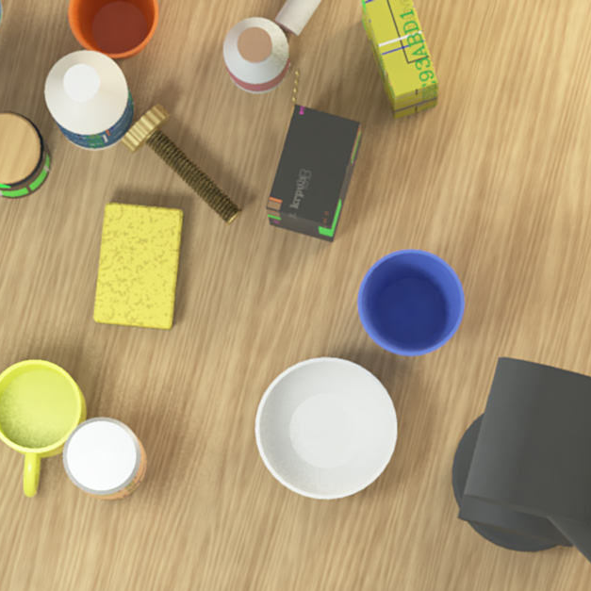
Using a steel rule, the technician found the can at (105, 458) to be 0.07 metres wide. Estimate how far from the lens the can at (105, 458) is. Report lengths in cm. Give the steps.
Real span ~ 7.0 cm (given)
Endpoints: (74, 428), (134, 488)
Apparent span = sqrt((134 - 74)**2 + (488 - 428)**2) = 85 px
Focal length ~ 5750 px
Depth = focal length * real span / apparent span = 5750 * 7.0 / 85 = 473.5 cm
